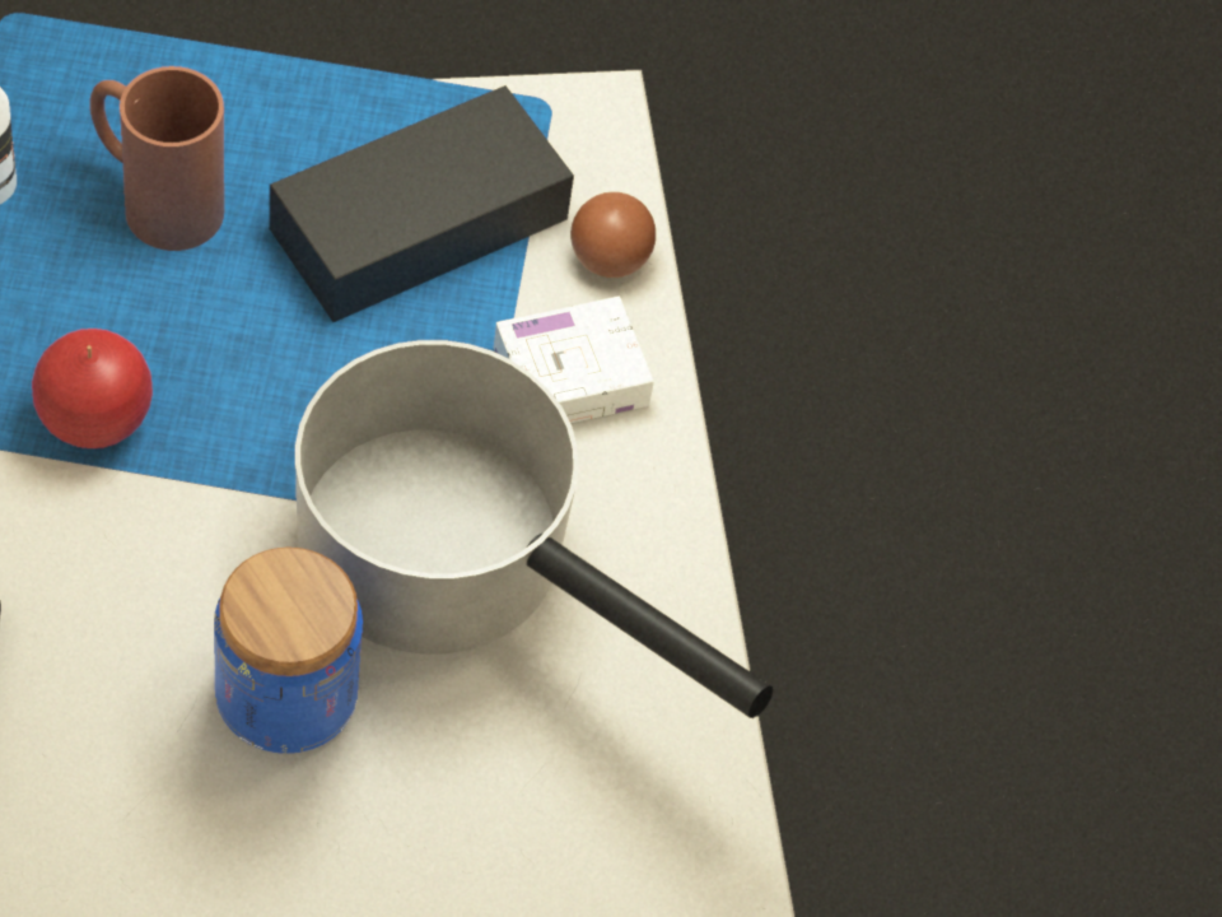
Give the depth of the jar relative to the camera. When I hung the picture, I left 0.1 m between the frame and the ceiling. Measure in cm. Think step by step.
Actual span ≈ 12.7 cm
Edges: (288, 548), (288, 753)
Span in pixels = 753 − 548 = 205 px
Focal length ≈ 2950 px
Distance from the camera = focal length × actual span / span in pixels = 2950 × 12.7 / 205 = 182.8 cm
